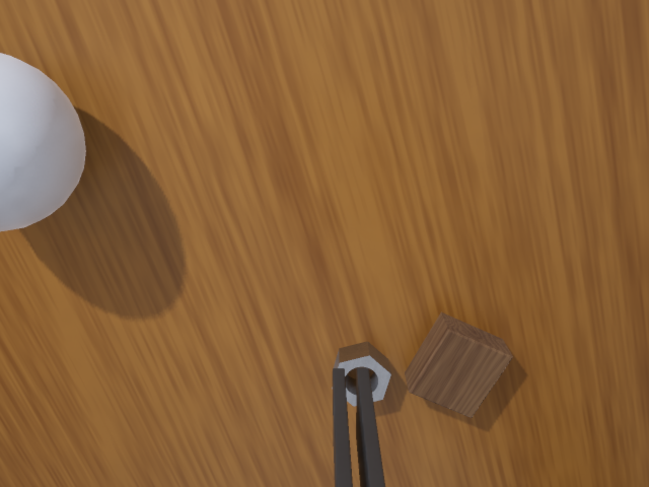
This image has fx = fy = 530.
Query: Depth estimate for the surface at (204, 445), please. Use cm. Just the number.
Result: 28.5
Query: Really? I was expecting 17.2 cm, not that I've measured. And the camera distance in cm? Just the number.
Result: 28.5
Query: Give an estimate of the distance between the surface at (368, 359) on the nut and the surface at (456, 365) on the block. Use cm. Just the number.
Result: 4.1
